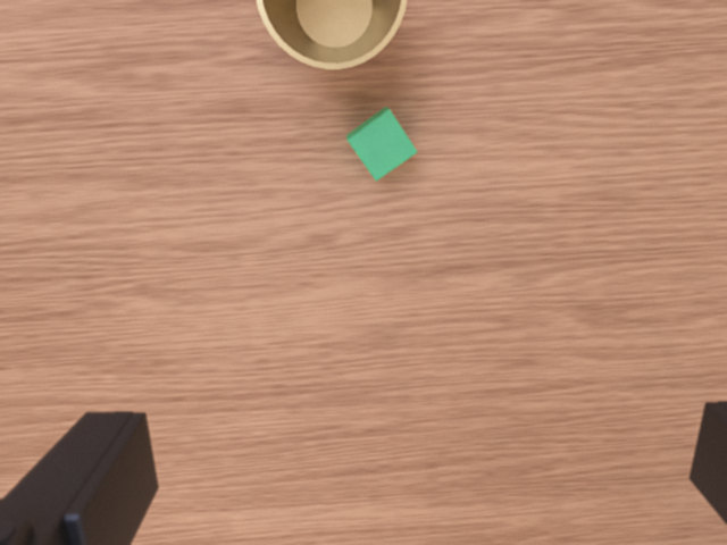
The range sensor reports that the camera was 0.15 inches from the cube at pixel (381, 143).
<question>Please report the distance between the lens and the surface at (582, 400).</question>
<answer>19 inches</answer>
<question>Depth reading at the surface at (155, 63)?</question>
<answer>15 inches</answer>
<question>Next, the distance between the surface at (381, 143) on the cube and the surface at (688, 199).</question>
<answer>9.7 inches</answer>
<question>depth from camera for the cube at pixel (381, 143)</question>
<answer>It looks closer to 14.6 inches, so I'd double-check that 0.15 inches.</answer>
